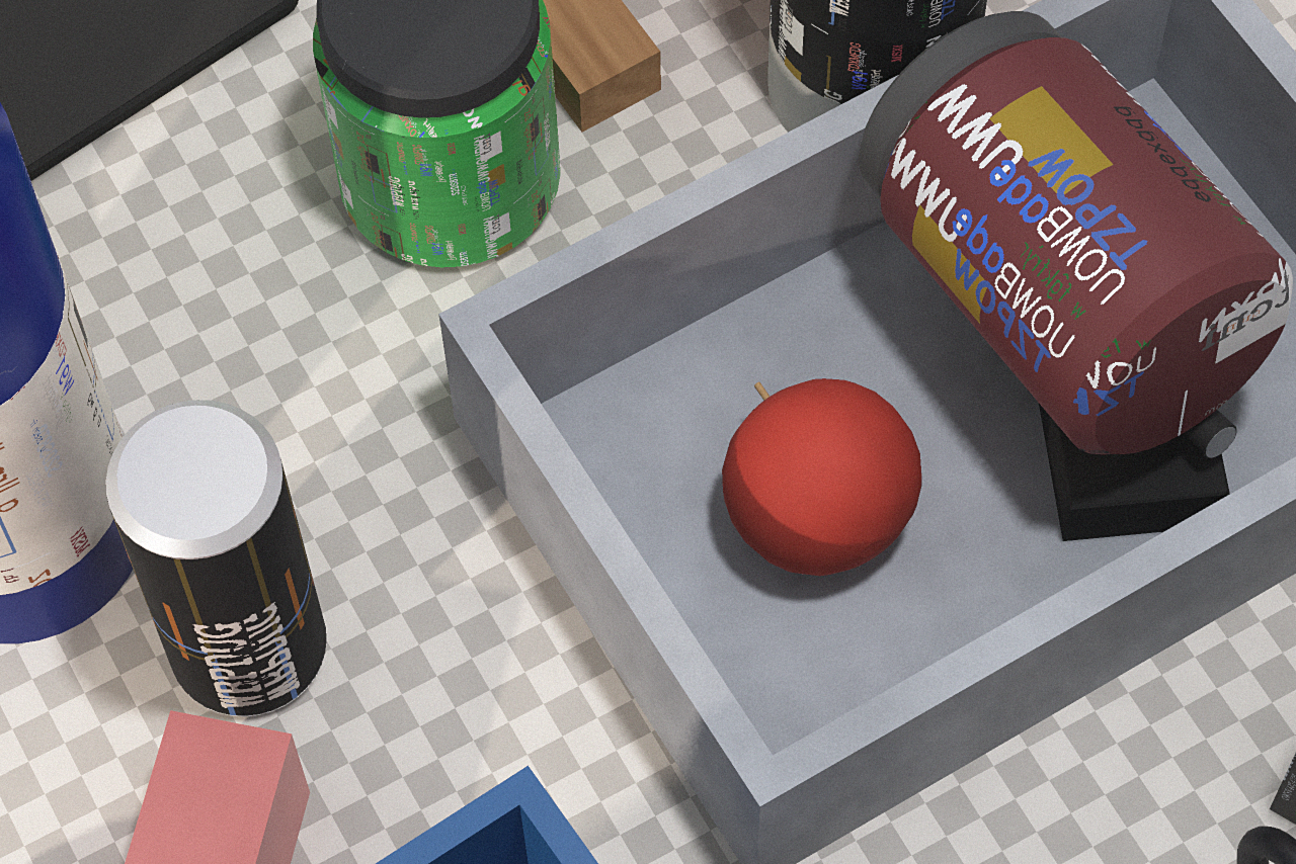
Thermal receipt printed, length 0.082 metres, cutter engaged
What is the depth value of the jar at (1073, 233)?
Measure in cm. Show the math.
Physical span: about 15.1 cm
Edge pixels: (912, 60), (1225, 402)
Span in pixels = sqrt((1225 - 912)^2 + (402 - 60)^2) = 464 px
Focal length: about 3140 px
Depth = focal length * physical span / span in pixels = 3140 * 15.1 / 464 = 102.2 cm
